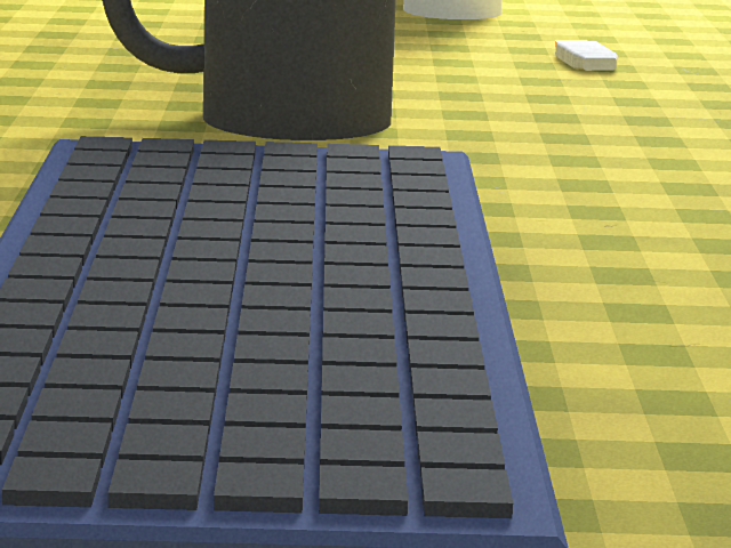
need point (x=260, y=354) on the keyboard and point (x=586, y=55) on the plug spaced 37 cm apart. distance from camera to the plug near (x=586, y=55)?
86.2 cm.
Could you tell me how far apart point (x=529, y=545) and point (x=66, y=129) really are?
39.5 cm.
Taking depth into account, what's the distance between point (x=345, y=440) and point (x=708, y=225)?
25.8 cm.
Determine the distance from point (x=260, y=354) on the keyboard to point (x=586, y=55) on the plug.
43.8 cm.
